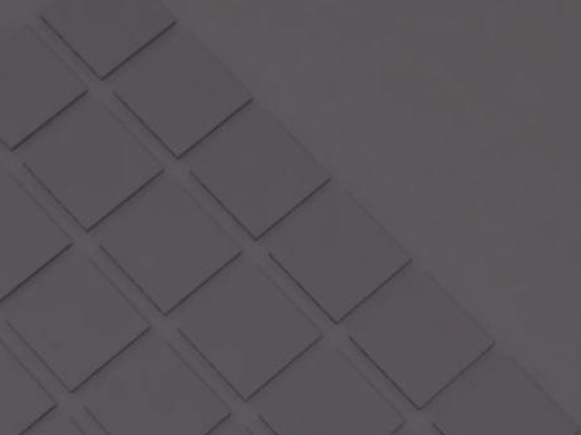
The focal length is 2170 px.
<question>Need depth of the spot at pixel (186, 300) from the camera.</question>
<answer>13.4 inches.</answer>
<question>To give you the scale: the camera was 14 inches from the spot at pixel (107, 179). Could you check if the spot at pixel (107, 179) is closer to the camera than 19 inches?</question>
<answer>Yep.</answer>
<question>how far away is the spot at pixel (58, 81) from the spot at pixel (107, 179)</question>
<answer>0.8 inches.</answer>
